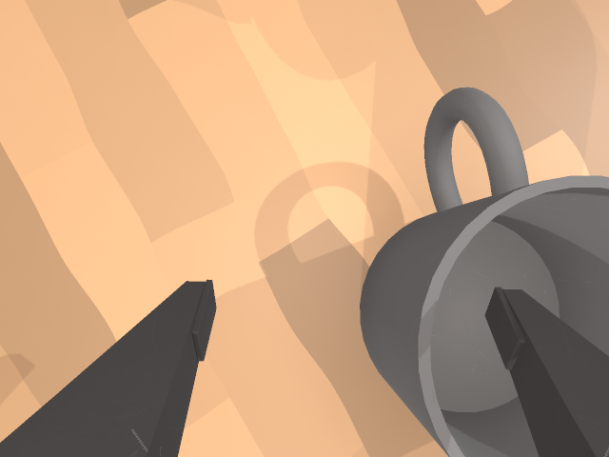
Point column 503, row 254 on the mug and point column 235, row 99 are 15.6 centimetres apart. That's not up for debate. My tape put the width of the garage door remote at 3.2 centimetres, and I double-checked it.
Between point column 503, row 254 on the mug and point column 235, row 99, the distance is 15.6 centimetres.
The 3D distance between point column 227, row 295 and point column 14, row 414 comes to 11.5 centimetres.
